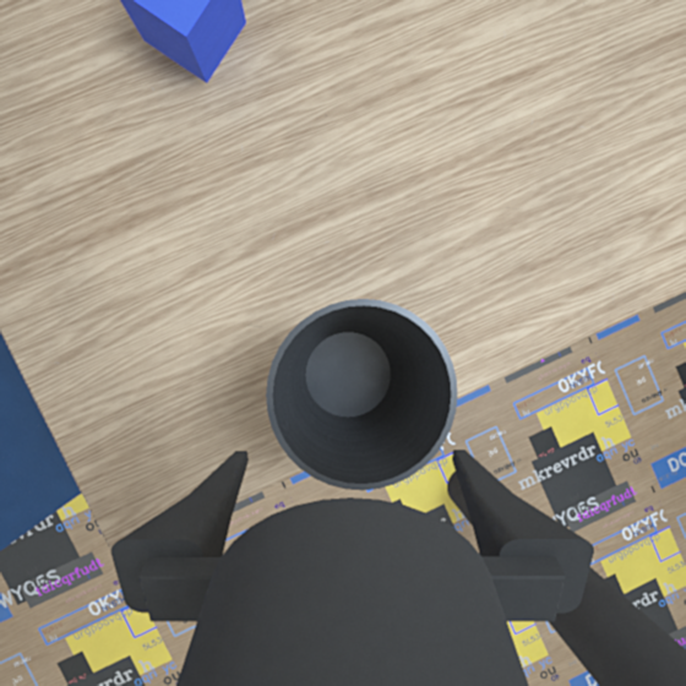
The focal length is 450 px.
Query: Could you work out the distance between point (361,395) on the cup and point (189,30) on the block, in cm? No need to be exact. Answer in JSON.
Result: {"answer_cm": 23}
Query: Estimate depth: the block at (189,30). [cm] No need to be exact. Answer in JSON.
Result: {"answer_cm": 24}
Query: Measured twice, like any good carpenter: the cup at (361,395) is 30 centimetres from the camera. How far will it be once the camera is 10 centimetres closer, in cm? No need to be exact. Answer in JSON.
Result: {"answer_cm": 20}
